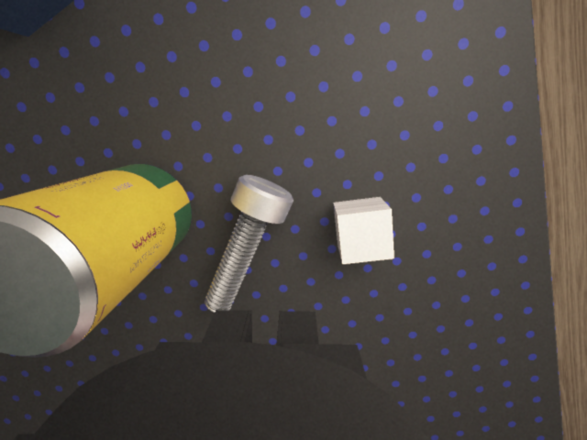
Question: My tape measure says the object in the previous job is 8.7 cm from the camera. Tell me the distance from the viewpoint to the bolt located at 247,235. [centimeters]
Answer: 21.9 cm

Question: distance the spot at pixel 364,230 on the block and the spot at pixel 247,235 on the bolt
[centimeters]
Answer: 7.5 cm

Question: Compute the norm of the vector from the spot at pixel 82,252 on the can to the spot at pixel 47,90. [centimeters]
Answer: 16 cm

